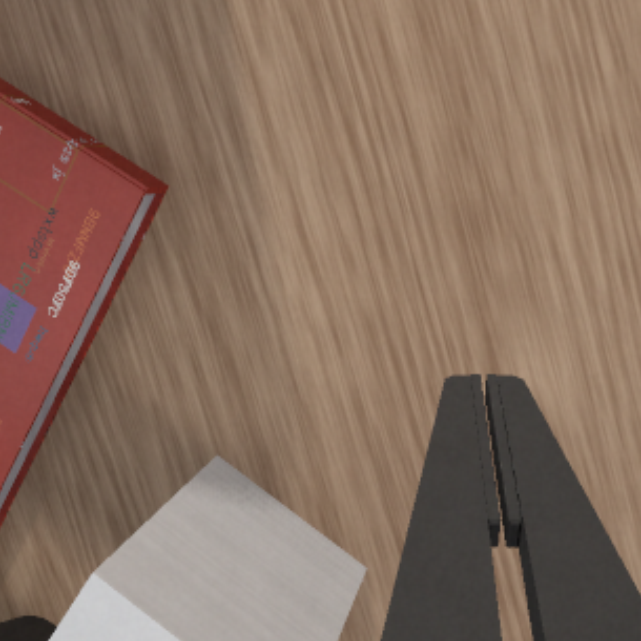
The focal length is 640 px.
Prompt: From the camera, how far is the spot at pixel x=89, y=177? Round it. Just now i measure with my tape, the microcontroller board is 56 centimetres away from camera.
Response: roughly 17 centimetres

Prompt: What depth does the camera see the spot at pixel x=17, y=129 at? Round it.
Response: roughly 17 centimetres

